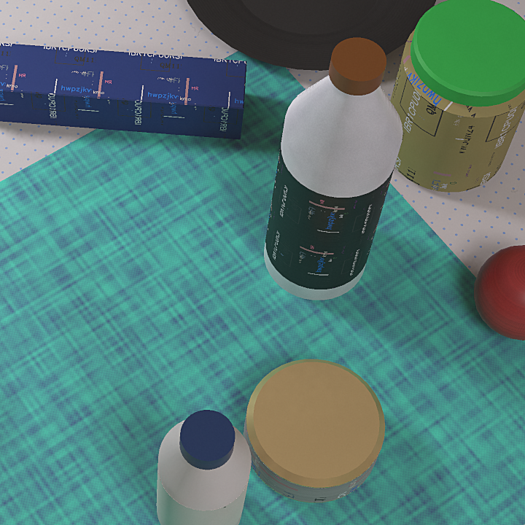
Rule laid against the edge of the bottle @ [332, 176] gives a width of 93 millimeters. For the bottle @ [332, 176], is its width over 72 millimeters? yes
